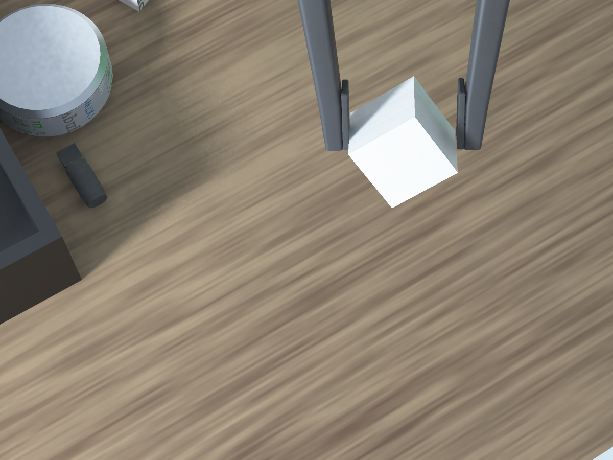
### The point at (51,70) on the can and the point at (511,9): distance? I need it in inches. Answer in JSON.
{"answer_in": 12.5}

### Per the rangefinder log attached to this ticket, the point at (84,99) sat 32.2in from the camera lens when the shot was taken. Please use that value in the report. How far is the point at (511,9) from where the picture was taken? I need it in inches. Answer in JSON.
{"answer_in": 34.8}

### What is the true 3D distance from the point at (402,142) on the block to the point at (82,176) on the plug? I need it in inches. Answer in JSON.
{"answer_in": 15.8}

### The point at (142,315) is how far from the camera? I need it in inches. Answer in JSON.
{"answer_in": 31.4}

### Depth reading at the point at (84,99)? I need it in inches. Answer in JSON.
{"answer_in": 32.2}

